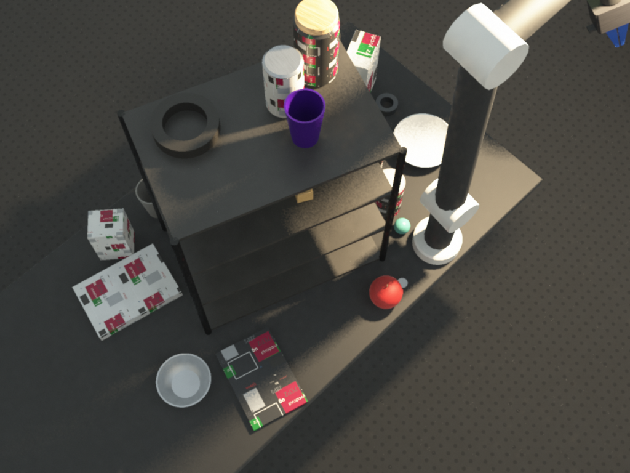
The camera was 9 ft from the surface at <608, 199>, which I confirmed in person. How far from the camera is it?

9 ft

